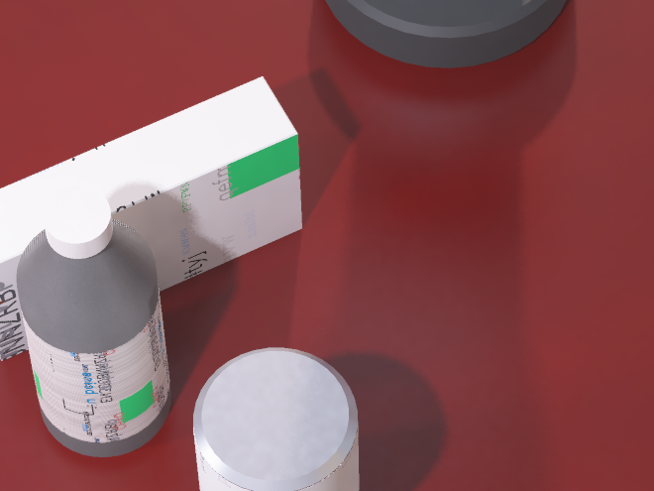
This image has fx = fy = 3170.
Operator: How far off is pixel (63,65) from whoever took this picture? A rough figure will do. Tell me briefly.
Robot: 166 cm from the camera.
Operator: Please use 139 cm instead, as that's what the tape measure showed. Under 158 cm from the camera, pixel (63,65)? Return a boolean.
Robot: True
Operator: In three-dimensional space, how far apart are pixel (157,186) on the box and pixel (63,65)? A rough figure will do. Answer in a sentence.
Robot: I get 14 cm.
